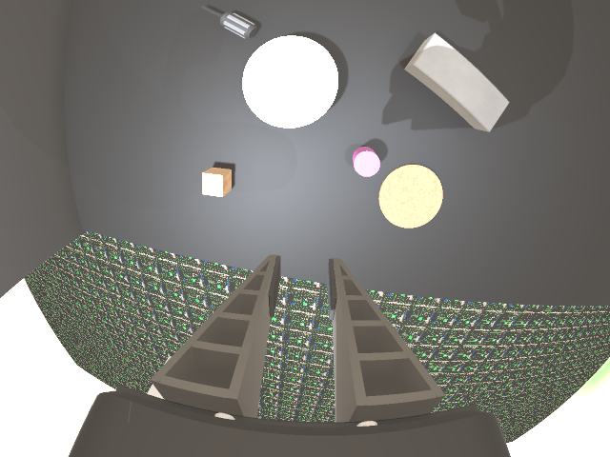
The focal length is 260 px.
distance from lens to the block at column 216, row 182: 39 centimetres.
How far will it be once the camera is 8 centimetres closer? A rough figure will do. 31 centimetres
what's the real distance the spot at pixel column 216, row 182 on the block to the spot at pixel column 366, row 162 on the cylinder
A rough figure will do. 23 centimetres
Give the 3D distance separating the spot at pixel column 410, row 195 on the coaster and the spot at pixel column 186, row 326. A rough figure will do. 243 centimetres
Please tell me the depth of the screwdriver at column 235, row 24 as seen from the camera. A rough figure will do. 29 centimetres
